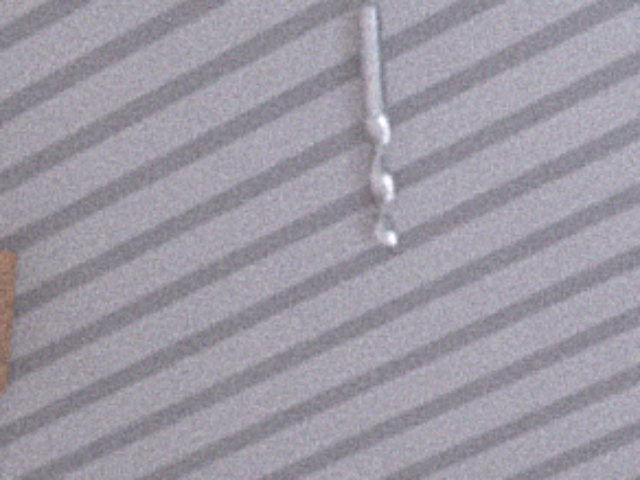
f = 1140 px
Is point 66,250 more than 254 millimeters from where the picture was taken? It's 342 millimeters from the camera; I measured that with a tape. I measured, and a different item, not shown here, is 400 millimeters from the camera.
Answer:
Yes
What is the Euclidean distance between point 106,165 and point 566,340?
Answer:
147 millimeters
